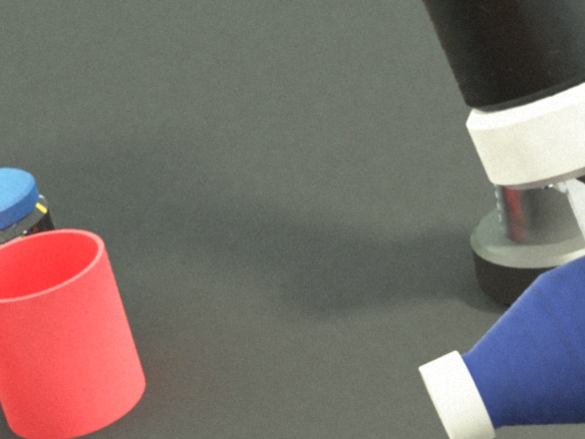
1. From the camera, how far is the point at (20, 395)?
85.2 centimetres
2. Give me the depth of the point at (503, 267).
86.9 centimetres
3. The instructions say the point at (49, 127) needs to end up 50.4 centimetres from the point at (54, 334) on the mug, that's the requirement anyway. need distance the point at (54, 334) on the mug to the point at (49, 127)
54.1 centimetres
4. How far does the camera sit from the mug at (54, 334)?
83.2 centimetres
